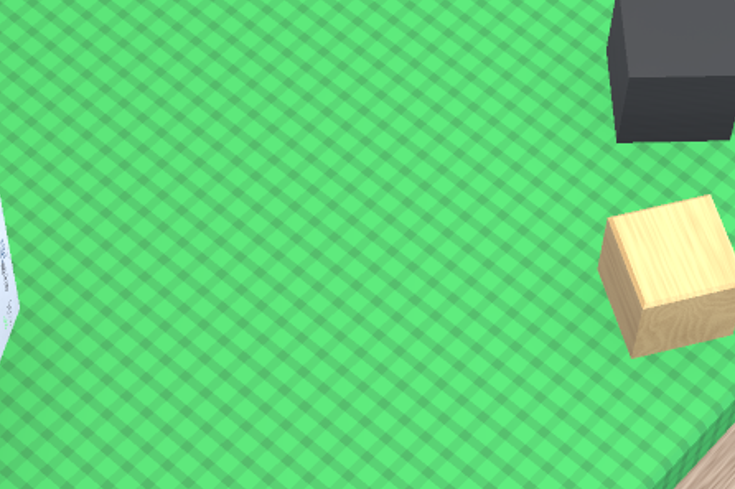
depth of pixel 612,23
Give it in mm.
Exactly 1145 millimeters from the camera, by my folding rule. 1145
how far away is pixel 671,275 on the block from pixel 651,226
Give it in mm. 24
